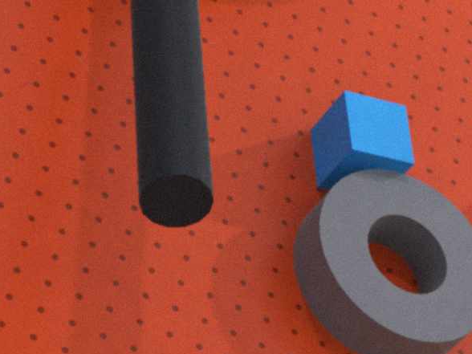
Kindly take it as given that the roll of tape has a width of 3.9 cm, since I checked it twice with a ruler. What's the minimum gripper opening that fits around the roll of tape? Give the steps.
Actual size ≈ 3.9 cm (from the question)
So the width is 3.9 cm.
